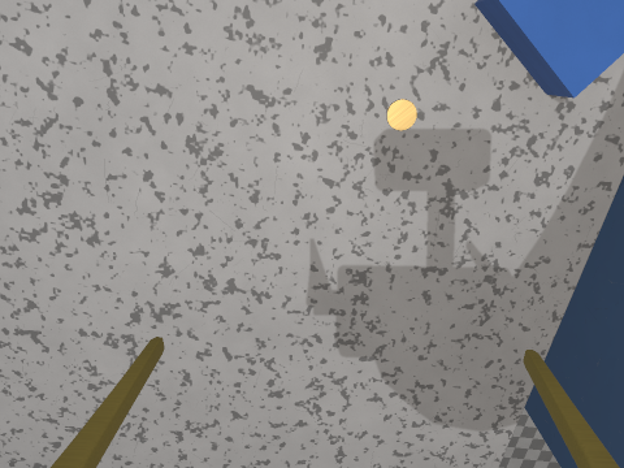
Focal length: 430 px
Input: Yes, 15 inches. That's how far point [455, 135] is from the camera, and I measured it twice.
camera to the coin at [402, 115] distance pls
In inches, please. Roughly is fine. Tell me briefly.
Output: It's 15 inches away.
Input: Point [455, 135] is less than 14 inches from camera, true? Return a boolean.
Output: False
